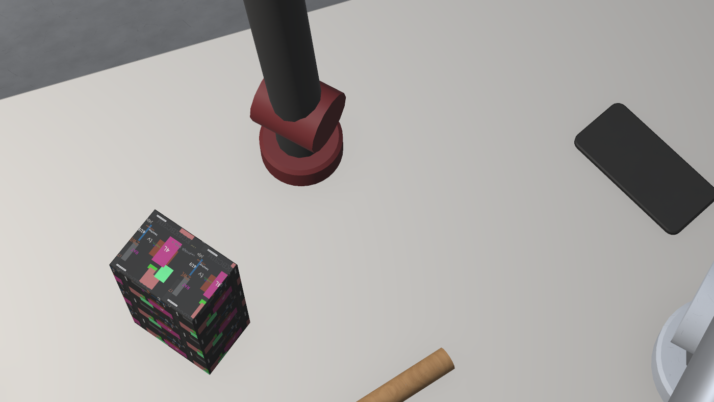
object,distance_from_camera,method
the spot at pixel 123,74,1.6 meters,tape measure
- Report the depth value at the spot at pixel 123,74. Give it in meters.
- 1.6 meters.
